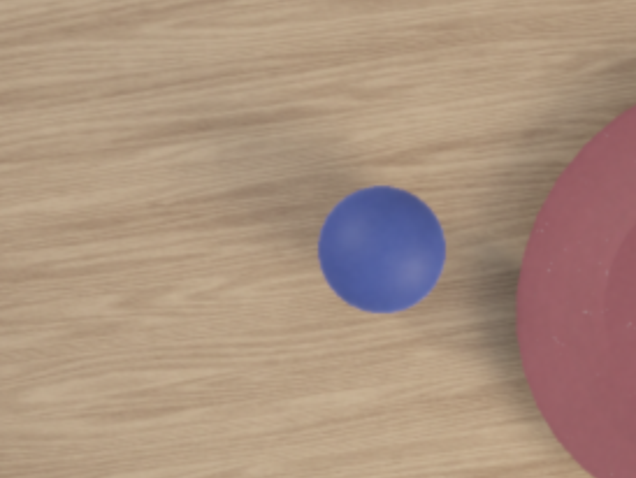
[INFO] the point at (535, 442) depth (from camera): 39 centimetres
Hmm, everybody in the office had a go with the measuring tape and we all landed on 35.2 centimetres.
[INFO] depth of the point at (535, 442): 35.2 centimetres
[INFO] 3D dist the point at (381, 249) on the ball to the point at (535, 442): 14.9 centimetres
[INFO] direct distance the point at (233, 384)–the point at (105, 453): 7.9 centimetres
